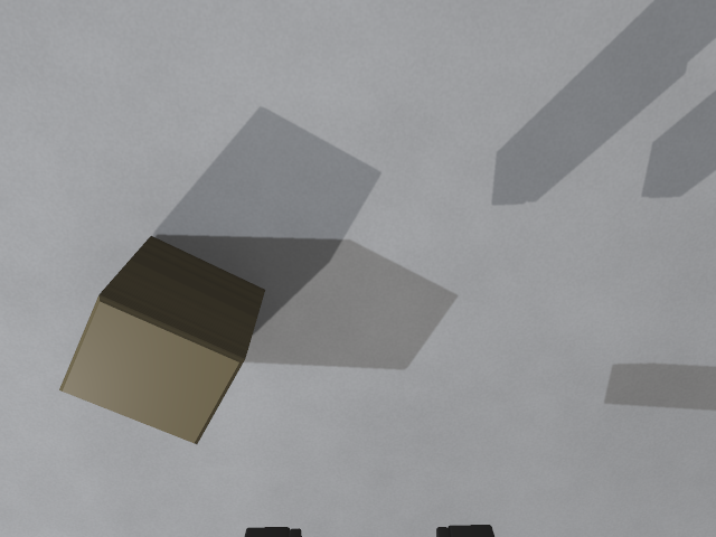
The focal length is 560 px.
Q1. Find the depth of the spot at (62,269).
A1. The distance from the camera to the spot at (62,269) is 5.3 inches.

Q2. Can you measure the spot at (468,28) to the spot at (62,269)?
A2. The vector from the spot at (468,28) to the spot at (62,269) has a length of 4.3 inches.

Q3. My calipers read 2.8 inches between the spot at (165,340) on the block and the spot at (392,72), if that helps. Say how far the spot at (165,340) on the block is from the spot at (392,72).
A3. Going straight from the spot at (165,340) on the block to the spot at (392,72) covers 2.8 inches.

